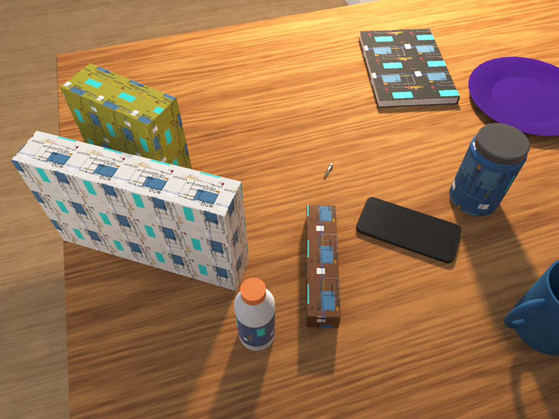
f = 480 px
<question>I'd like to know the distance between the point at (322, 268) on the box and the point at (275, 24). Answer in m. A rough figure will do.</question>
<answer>about 0.68 m</answer>
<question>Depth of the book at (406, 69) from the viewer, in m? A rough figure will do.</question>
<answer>about 0.99 m</answer>
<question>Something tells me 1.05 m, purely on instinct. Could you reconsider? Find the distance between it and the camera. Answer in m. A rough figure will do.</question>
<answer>about 0.99 m</answer>
